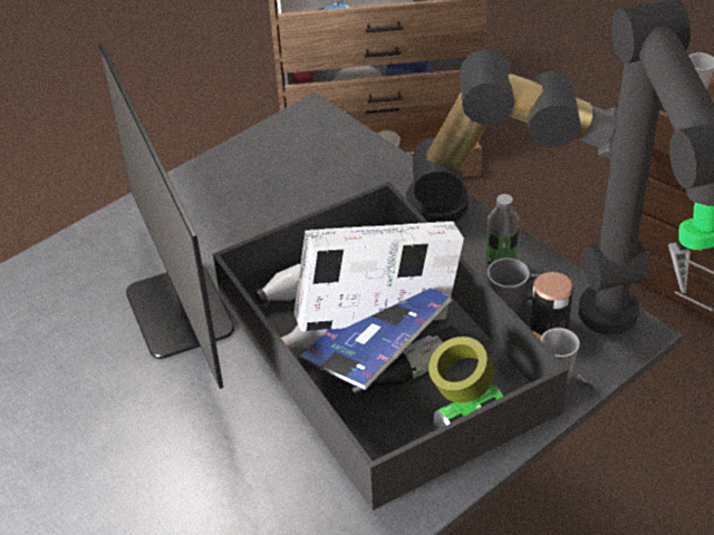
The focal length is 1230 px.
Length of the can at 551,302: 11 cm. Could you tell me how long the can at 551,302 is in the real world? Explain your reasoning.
Actual size ≈ 11.0 cm, as given
There's nothing to calculate: the length is 11.0 cm.
